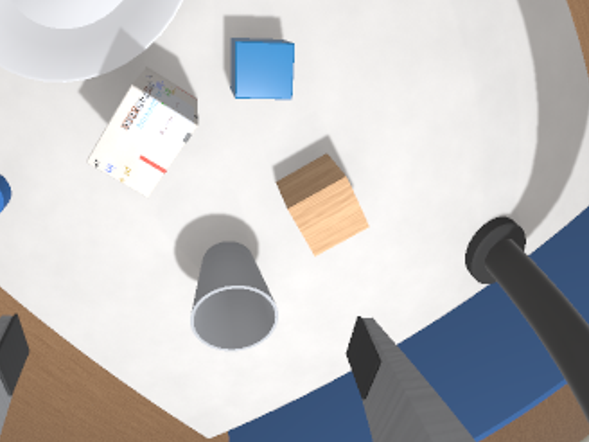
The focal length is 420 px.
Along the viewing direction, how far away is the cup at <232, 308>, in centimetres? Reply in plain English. In camera coordinates, the cup at <232, 308> has a depth of 41.8 centimeters.
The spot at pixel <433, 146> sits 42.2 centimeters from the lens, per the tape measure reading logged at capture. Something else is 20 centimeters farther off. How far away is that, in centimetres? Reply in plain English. That comes to 62.2 centimeters.
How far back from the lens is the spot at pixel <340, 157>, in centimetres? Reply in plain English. The spot at pixel <340, 157> has a depth from the camera of 40.6 centimeters.
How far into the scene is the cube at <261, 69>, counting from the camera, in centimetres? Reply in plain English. The cube at <261, 69> is at a depth of 30.6 centimeters.
